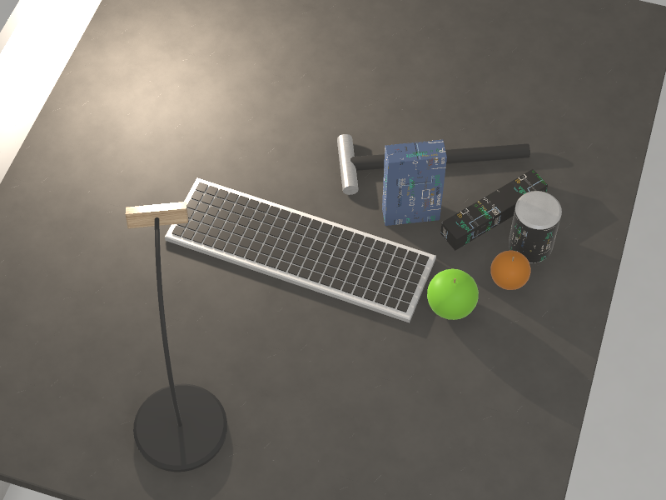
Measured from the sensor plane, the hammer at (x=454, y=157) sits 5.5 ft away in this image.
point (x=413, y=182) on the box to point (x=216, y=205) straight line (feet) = 0.8
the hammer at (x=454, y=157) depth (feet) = 5.5
